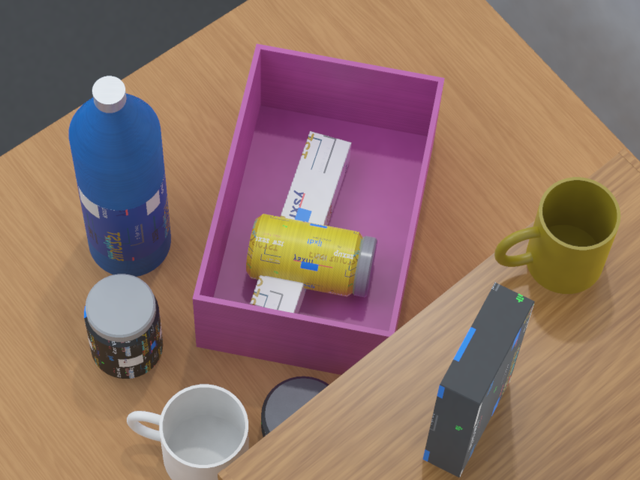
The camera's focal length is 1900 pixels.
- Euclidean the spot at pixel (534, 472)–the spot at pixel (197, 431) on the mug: 0.43m
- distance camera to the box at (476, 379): 1.47m
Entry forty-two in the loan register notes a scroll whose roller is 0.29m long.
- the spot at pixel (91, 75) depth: 2.93m
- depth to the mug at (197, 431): 1.92m
